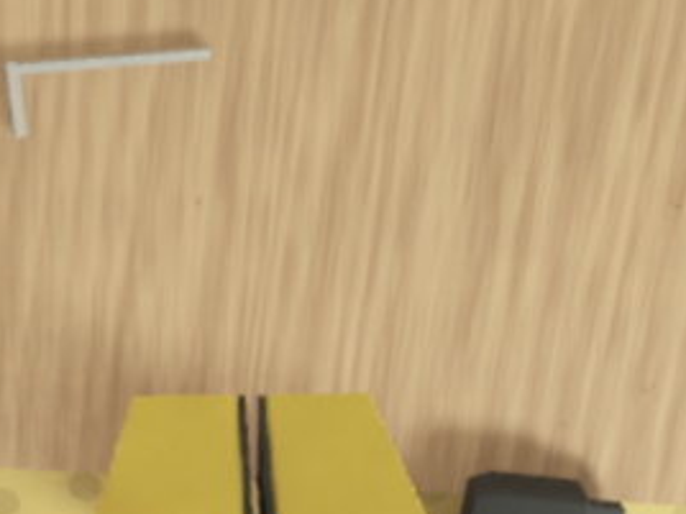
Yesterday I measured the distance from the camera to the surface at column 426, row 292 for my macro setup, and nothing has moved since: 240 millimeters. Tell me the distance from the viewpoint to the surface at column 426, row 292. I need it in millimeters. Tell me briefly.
Using the given value, 240 millimeters.
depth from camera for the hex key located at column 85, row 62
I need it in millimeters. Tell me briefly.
The camera is 213 millimeters from the hex key located at column 85, row 62.
